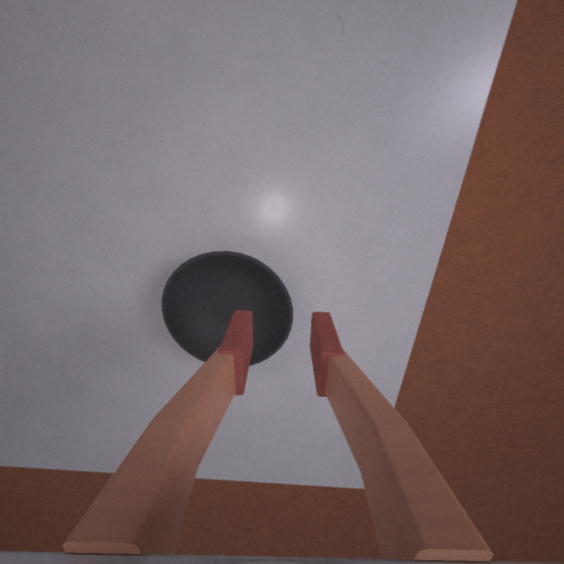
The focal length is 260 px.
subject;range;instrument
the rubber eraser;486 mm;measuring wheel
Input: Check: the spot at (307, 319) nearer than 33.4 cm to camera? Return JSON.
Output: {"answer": true}
